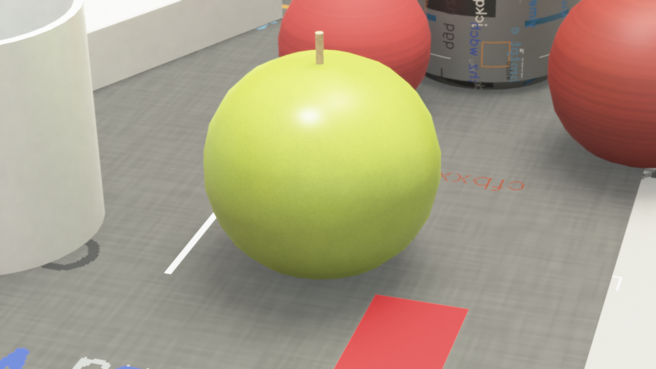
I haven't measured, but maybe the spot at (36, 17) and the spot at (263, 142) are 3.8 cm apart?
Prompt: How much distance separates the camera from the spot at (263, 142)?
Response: Approximately 44 cm.

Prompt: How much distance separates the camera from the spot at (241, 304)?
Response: That's 46.5 cm.

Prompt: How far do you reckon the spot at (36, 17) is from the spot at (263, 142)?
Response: Around 12 cm, point to point.

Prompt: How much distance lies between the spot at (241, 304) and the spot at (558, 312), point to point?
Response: About 9.9 cm apart.

